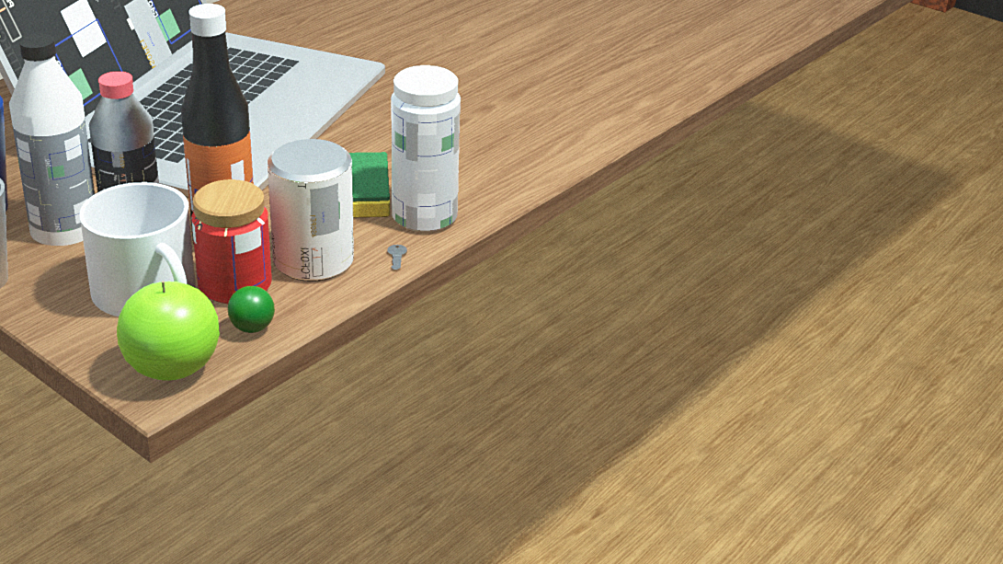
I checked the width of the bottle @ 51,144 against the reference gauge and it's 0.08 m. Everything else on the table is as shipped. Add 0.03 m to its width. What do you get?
0.11 m.
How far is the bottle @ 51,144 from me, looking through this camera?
1.59 m.
